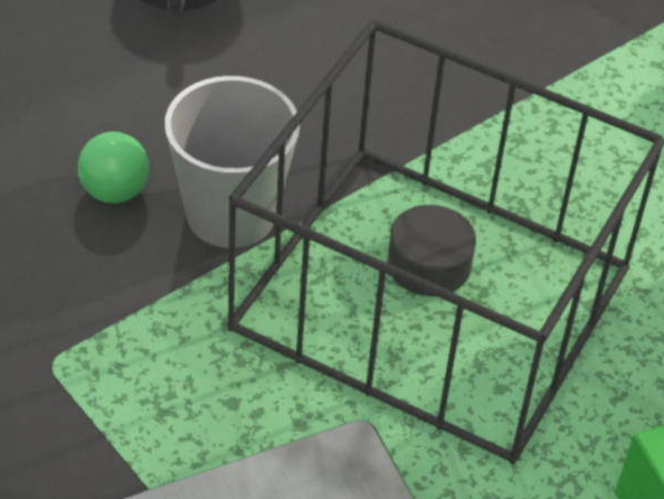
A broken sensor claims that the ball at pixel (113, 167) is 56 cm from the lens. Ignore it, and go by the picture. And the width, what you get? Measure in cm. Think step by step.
Depth ~ 107.1 cm
Endpoints: (78, 167), (148, 167)
Apparent size = 148 - 78 = 70 px
Focal length ~ 1790 px
Real size = depth * apparent size / focal length = 107.1 * 70 / 1790 = 4.2 cm
